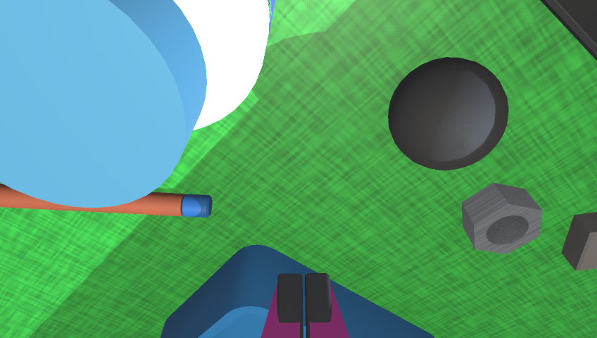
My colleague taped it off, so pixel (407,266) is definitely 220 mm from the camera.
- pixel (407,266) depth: 220 mm
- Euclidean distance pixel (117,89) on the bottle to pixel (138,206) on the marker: 151 mm
